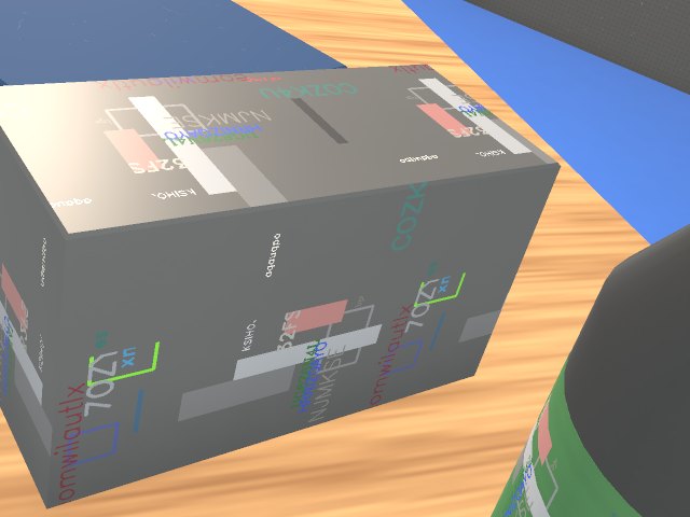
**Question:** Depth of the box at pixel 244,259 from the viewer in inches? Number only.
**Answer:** 7.8

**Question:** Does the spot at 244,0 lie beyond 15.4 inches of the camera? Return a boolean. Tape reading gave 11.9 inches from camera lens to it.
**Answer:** false

